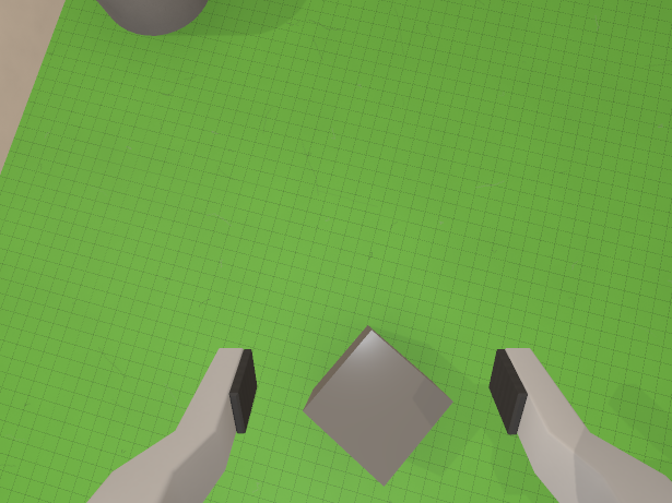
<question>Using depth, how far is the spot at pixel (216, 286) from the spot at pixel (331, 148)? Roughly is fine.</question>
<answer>~11 centimetres</answer>
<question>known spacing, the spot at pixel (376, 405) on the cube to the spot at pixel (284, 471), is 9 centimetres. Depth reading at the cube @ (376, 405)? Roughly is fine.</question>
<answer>The camera is 19 centimetres from the cube @ (376, 405).</answer>
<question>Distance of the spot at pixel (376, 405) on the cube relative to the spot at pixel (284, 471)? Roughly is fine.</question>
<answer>No need to estimate: it's 9 centimetres.</answer>
